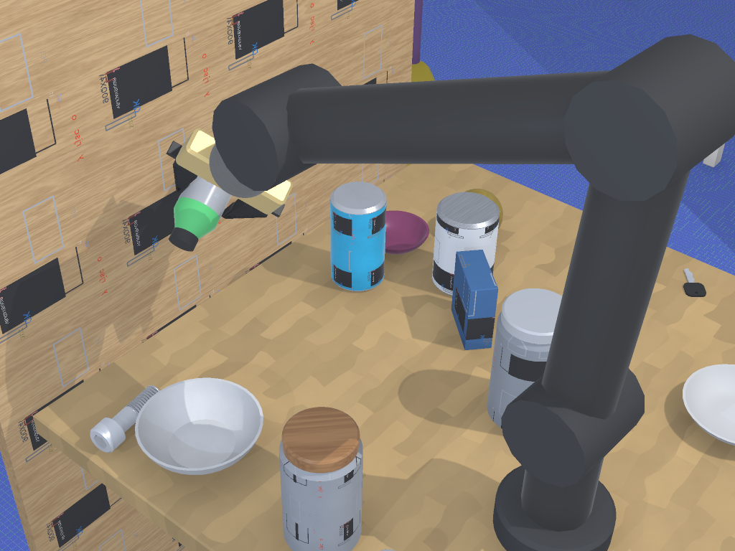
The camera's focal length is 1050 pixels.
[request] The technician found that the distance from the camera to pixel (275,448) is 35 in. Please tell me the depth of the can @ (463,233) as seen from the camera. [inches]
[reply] That's 39 in.
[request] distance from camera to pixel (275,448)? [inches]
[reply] 35 in.
